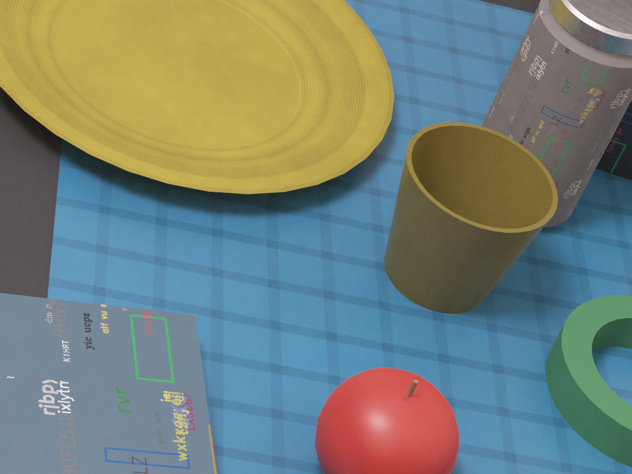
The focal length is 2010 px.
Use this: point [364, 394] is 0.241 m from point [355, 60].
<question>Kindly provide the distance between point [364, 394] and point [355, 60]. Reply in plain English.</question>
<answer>I'll go with the given 0.241 m.</answer>
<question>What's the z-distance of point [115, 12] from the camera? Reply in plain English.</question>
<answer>It's 0.886 m away.</answer>
